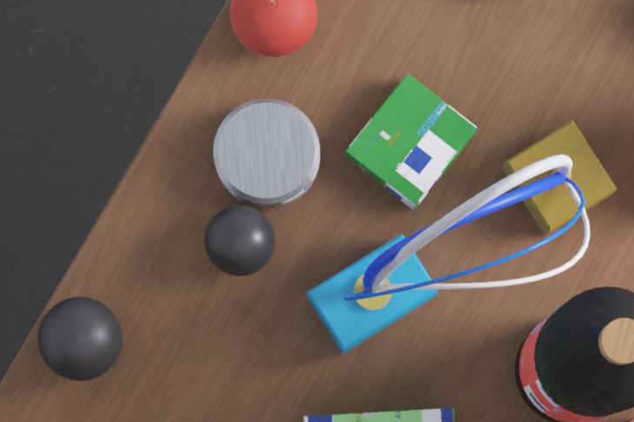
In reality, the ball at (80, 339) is 0.07 meters wide.
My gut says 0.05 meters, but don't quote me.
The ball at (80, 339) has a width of 0.07 meters.
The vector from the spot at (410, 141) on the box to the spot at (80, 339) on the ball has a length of 0.31 meters.
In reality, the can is 0.08 meters wide.
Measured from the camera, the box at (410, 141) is 1.69 meters away.
